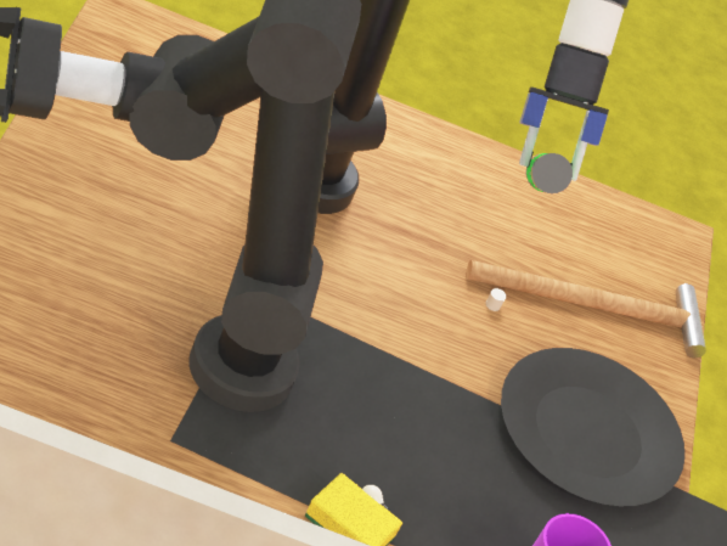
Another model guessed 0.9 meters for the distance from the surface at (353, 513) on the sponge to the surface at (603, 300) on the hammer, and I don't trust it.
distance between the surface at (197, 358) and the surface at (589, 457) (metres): 0.5
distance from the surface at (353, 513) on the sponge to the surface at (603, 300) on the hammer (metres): 0.5
